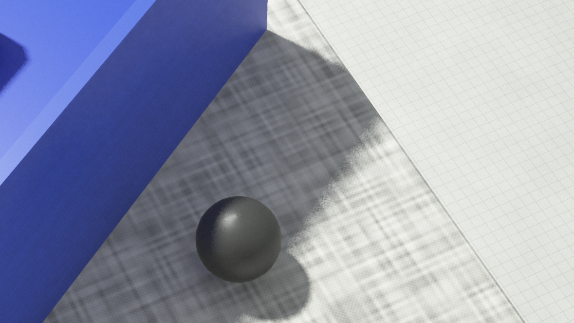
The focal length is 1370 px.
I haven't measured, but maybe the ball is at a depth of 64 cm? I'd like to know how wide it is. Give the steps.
Depth: about 64.8 cm
Edges: (200, 258), (276, 220)
Apparent size = sqrt((276 - 200)^2 + (258 - 220)^2) = 85 px
Physical size = depth * apparent size / focal length = 64.8 * 85 / 1370 = 4.0 cm
